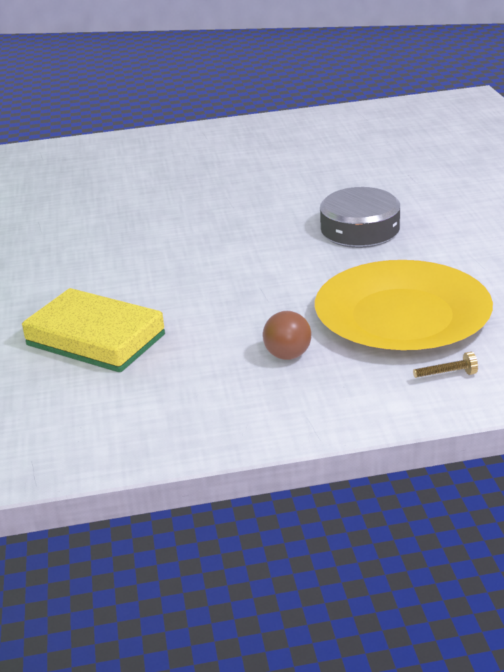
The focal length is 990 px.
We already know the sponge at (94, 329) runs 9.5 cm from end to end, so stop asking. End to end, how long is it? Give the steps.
Real size ≈ 9.5 cm (your figure)
No estimate is needed, so the answer is 9.5 cm.
